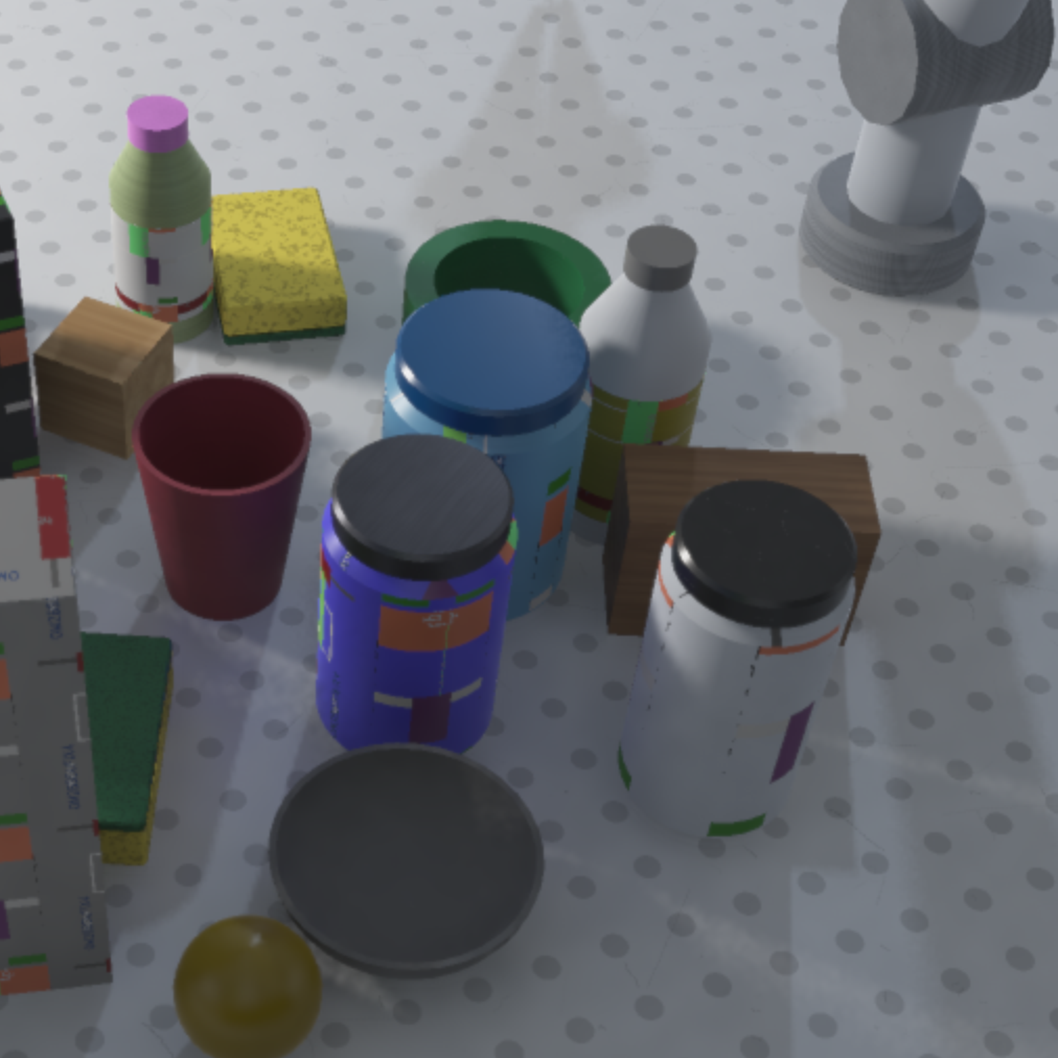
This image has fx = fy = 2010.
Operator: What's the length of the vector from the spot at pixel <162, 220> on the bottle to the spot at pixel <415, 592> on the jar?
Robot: 305 millimetres
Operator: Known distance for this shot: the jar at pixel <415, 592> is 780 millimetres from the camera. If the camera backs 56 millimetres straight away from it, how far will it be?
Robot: 836 millimetres
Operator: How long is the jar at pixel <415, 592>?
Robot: 130 millimetres
